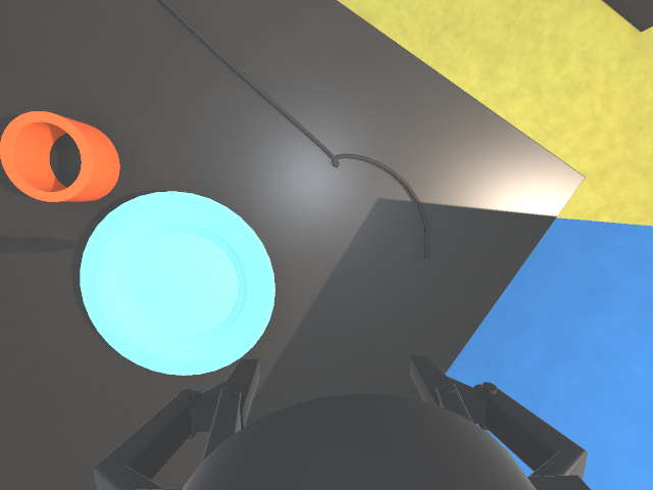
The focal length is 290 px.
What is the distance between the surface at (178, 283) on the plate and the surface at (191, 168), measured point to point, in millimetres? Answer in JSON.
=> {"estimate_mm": 156}
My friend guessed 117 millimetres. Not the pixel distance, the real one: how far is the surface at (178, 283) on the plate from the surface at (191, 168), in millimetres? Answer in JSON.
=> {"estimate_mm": 156}
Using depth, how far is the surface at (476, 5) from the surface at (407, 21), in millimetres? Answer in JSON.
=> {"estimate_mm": 274}
